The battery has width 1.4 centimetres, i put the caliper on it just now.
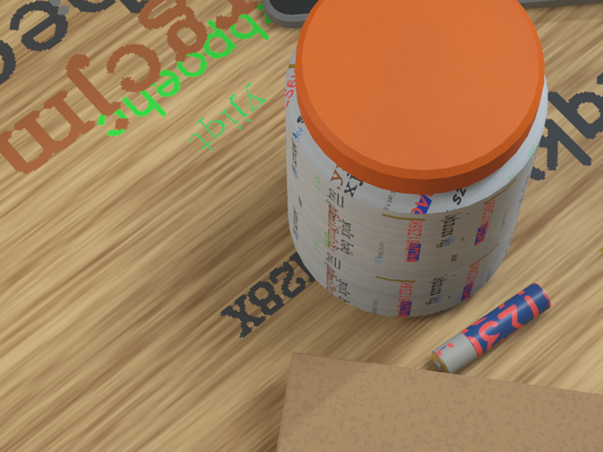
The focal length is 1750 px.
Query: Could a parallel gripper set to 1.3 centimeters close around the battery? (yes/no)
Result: No.
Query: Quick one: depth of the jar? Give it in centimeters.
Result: ~68 centimeters.
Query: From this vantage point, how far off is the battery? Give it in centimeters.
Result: ~80.7 centimeters.
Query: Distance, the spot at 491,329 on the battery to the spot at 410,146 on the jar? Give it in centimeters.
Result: ~15.4 centimeters.
